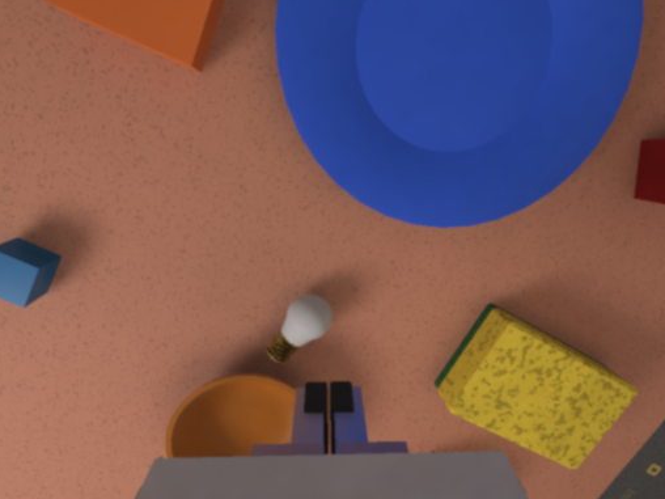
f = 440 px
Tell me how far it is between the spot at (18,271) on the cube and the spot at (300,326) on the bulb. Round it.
0.13 metres
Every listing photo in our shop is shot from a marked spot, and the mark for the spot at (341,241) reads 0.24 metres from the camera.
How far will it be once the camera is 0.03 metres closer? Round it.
0.21 metres
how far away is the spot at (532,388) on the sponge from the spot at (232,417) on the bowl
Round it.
0.17 metres
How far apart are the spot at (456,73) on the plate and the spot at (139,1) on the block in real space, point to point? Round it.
0.14 metres
